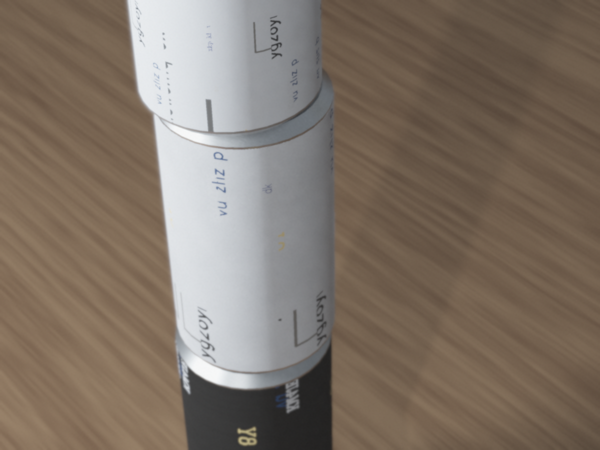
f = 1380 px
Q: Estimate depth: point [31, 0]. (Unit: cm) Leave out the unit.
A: 114.7
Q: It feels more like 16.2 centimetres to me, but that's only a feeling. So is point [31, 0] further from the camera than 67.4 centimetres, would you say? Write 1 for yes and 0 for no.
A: 1
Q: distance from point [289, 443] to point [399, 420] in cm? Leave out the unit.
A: 21.6
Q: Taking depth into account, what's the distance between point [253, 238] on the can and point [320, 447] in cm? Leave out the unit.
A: 13.7
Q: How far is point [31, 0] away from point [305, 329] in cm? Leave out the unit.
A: 68
